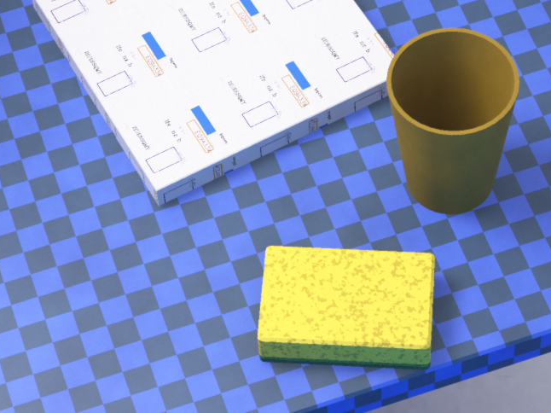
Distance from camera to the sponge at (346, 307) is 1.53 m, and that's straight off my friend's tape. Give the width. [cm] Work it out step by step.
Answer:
Depth = 153.0 cm (your figure)
Edges: (343, 365), (348, 249)
Size in the image = √((348 - 343)² + (365 - 249)²) = 116 px
Focal length ≈ 2360 px
Physical size = depth × size in the image / focal length = 153.0 × 116 / 2360 = 7.5 cm
